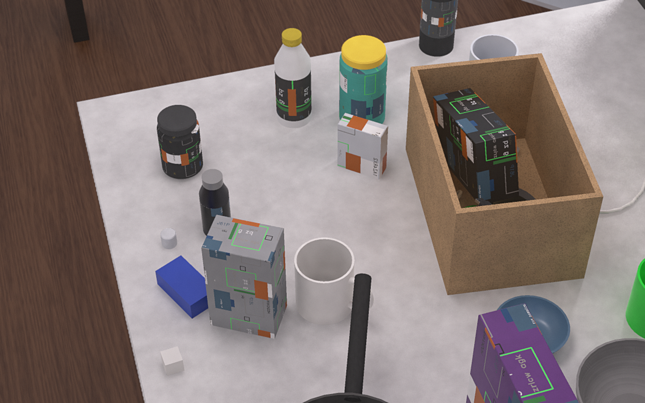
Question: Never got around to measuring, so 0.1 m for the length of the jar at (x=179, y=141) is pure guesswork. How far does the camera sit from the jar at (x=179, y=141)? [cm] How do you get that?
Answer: Actual span ~ 11.5 cm
Edges: (175, 104), (183, 178)
Span in pixels = sqrt((183 - 175)**2 + (178 - 104)**2) = 74 px
Focal length ~ 1210 px
Distance from the camera = focal length * actual span / span in pixels = 1210 * 11.5 / 74 = 188.0 cm
